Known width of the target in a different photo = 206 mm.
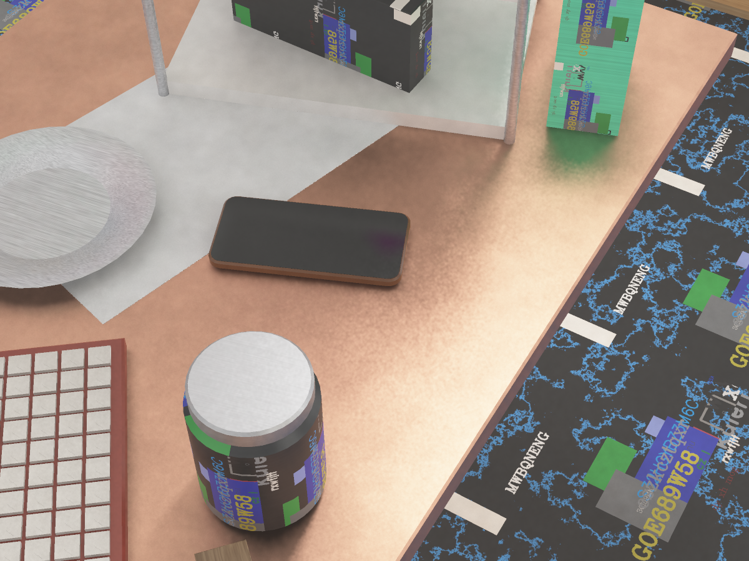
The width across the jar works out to 83 mm.
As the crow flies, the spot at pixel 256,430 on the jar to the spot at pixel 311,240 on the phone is 271 mm.
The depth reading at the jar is 740 mm.
